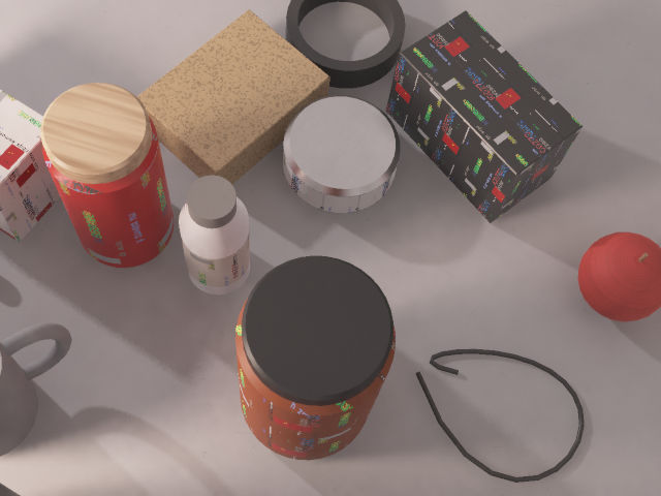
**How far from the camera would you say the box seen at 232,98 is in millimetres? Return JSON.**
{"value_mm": 660}

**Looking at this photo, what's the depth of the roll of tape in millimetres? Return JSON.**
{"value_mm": 693}

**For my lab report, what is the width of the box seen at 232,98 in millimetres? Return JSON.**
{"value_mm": 121}

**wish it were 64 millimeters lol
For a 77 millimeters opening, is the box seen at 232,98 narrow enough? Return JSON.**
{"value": false}

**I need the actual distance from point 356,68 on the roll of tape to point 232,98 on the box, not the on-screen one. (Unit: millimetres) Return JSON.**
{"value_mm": 101}

